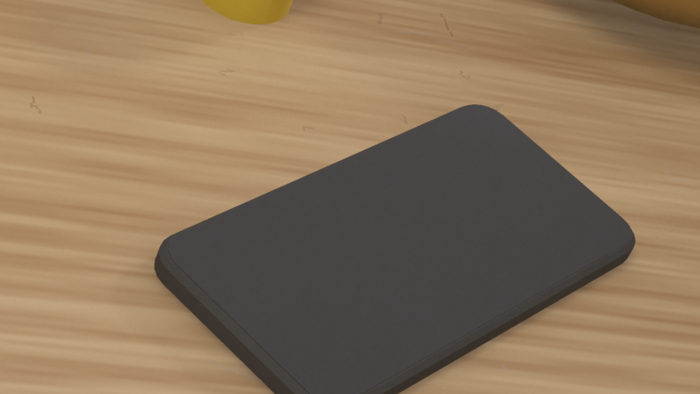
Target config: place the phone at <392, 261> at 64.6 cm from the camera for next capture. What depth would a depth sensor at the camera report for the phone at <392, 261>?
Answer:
56.7 cm
